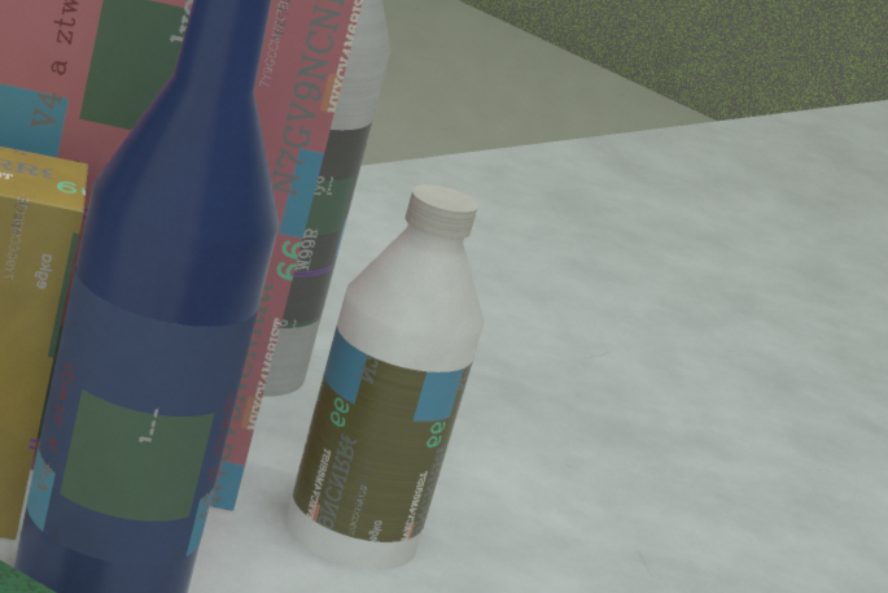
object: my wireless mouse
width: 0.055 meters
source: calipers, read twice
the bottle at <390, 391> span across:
0.063 meters
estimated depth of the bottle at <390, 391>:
1.075 meters
